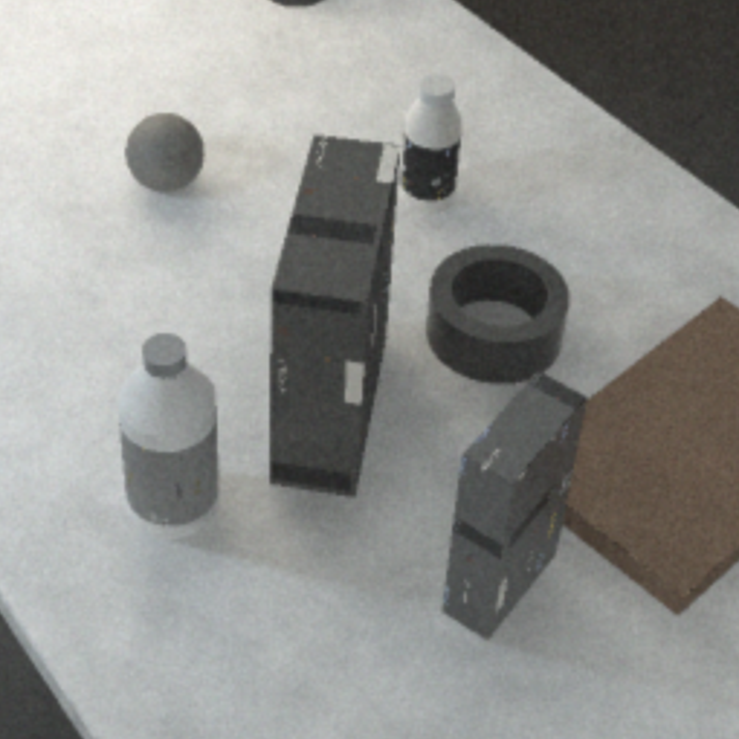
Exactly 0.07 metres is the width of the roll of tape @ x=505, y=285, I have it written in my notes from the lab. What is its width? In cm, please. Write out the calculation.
Physical size = 7.0 cm (your figure)
No estimate is needed, so the answer is 7.0 cm.
